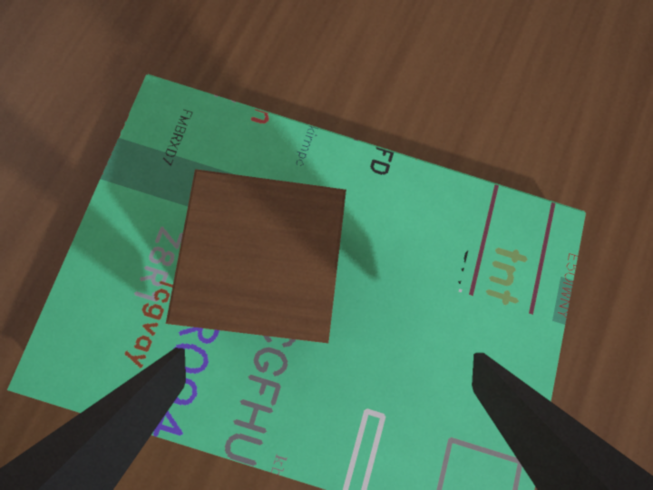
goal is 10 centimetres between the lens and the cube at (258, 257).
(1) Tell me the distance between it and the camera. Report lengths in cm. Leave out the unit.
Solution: 11
